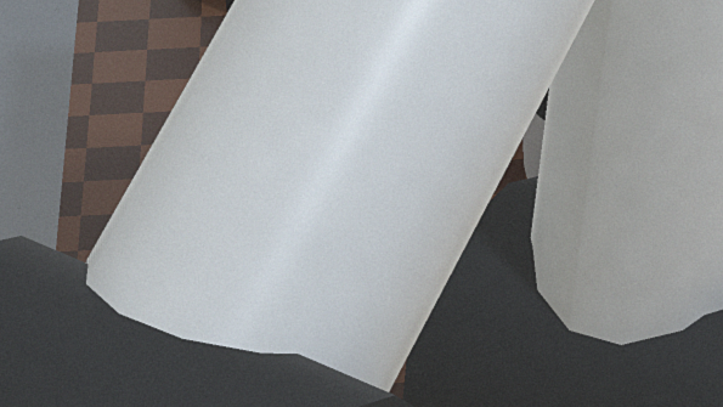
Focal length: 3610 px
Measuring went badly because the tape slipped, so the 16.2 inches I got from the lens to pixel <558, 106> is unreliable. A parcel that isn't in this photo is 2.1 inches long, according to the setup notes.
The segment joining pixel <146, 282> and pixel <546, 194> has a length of 11.1 inches.
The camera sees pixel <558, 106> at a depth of 43.2 inches.
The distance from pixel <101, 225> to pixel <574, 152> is 14.2 inches.
